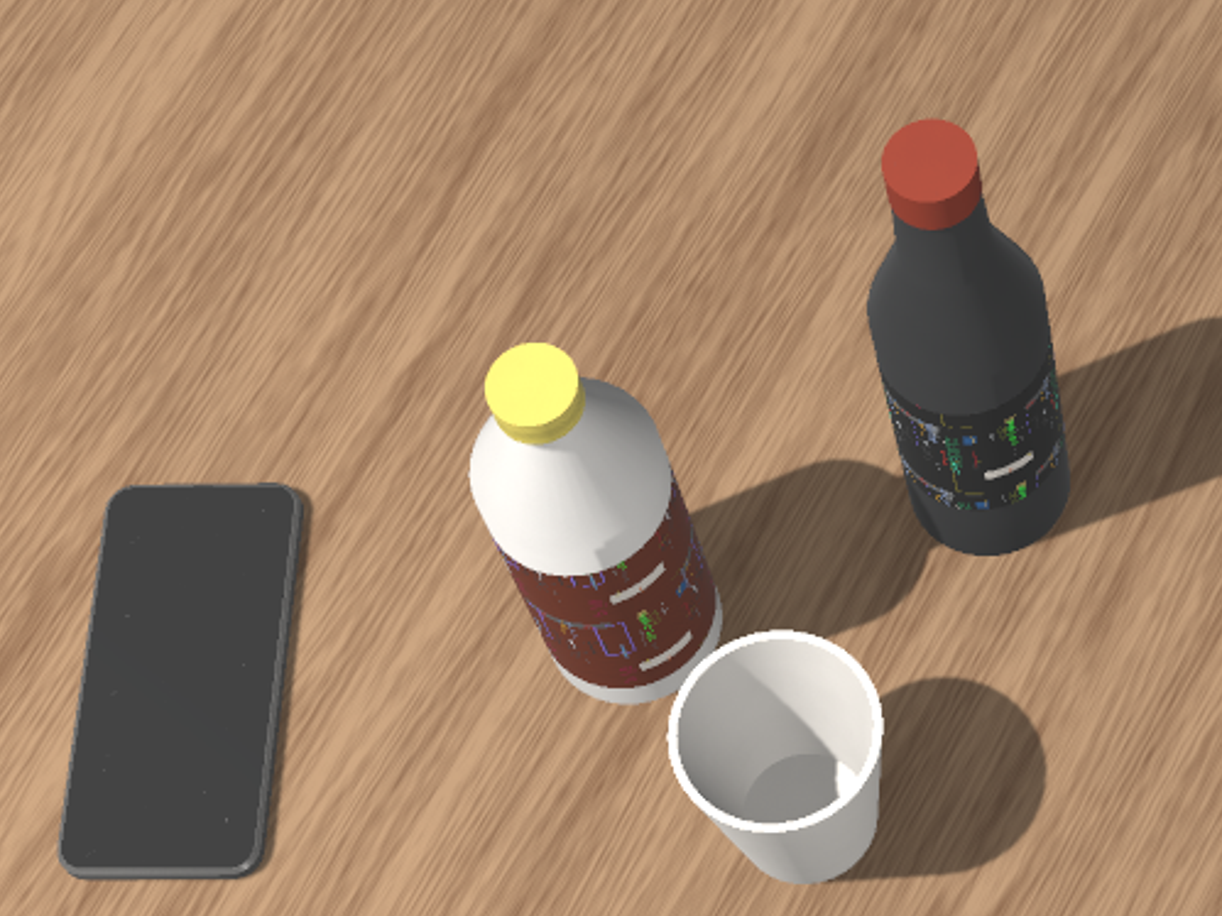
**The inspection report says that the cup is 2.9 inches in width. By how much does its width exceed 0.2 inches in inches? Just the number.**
2.7

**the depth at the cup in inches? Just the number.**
44.9

